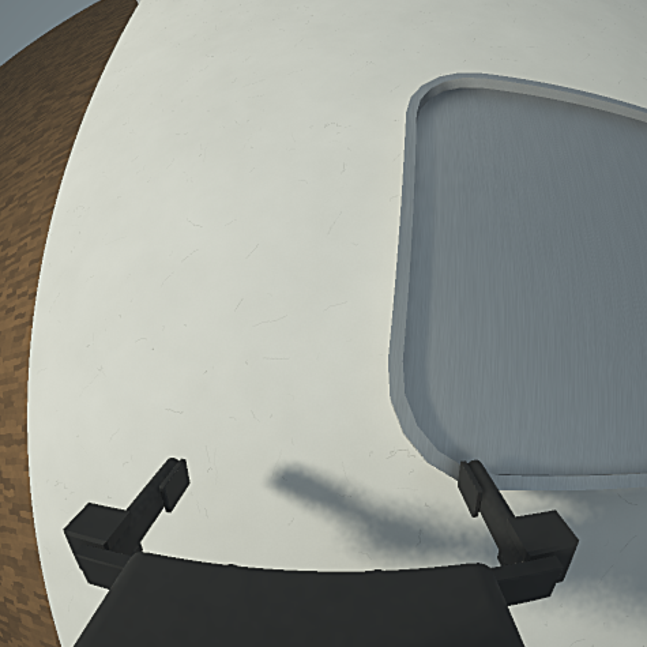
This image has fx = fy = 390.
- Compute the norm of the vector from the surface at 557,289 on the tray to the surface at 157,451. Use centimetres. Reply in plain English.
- 22 centimetres
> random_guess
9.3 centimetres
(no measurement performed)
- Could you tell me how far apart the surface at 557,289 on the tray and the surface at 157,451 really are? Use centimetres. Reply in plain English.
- About 22 centimetres, straight-line.
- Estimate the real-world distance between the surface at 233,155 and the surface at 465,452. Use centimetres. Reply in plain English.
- My estimate is 22.1 centimetres.
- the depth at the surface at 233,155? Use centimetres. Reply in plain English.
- Somewhere near 23.5 centimetres.
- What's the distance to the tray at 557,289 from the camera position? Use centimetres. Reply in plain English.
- 16.8 centimetres.
